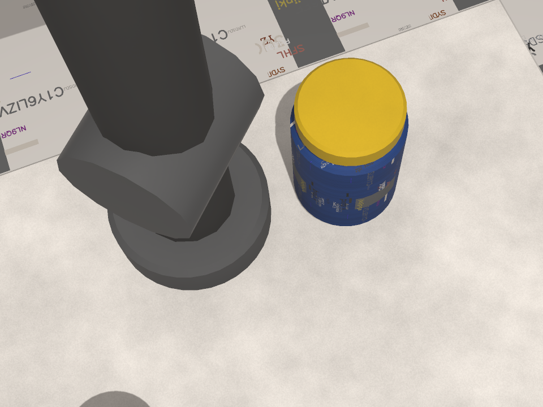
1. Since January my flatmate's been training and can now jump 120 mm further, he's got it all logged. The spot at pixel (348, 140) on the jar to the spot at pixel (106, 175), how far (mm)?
129 mm
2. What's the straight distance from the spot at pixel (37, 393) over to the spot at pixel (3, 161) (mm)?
896 mm
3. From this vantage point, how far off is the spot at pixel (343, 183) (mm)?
478 mm
